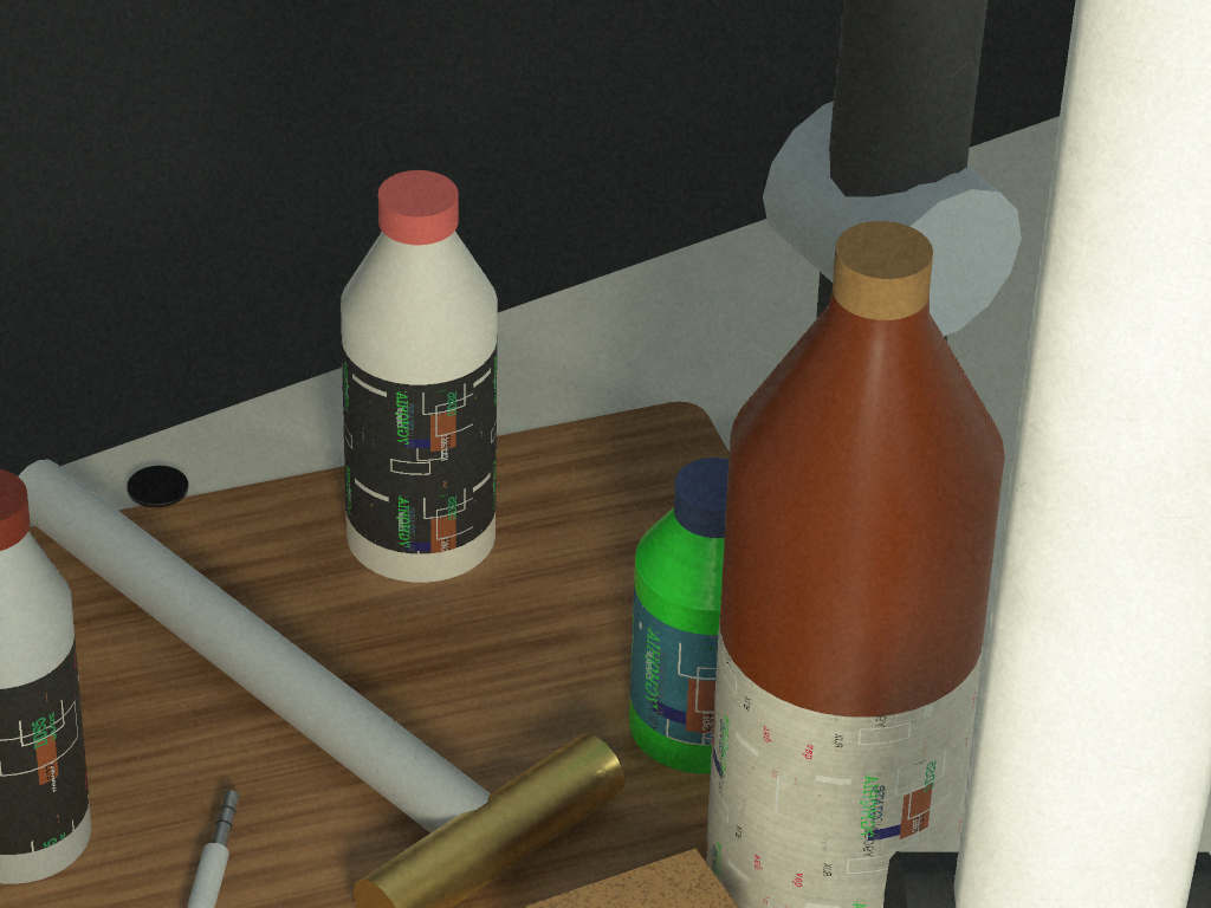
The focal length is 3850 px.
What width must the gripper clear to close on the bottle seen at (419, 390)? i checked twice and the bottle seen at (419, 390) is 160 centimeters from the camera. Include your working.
Depth ≈ 160.0 cm (given)
Opposite edges: (342, 376), (496, 376)
Size in pixels = 496 - 342 = 154 px
True size = depth · size in pixels / focal length = 160.0 · 154 / 3850 = 6.4 cm
